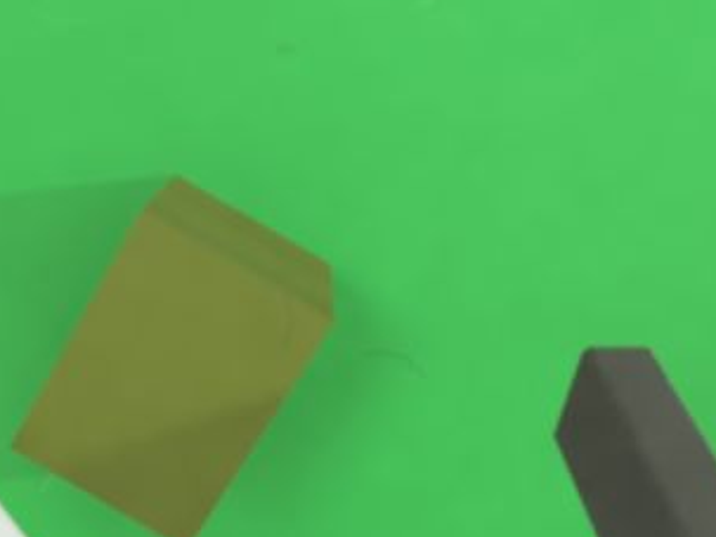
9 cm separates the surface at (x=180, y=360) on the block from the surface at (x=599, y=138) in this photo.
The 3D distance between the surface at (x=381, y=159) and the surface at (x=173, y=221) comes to 5 cm.
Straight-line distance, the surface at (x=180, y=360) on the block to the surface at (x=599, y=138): 9 cm.
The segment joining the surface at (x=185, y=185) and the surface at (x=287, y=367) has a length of 5 cm.
